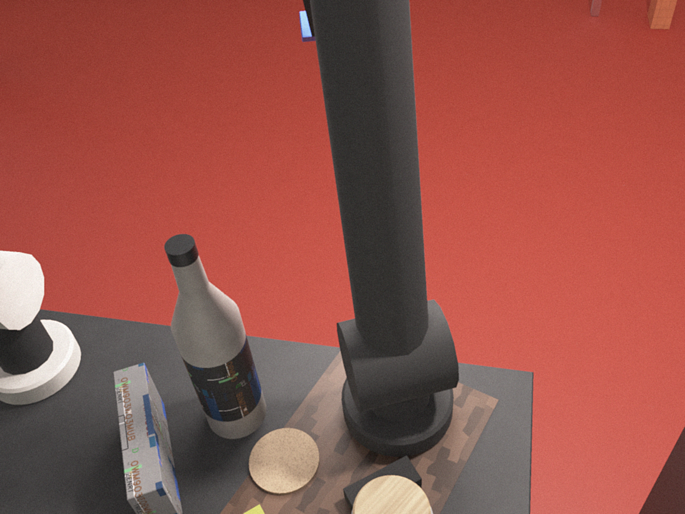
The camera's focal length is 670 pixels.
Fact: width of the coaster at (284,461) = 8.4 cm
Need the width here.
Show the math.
Physical span = 8.4 cm (your figure)
No estimate is needed, so the answer is 8.4 cm.
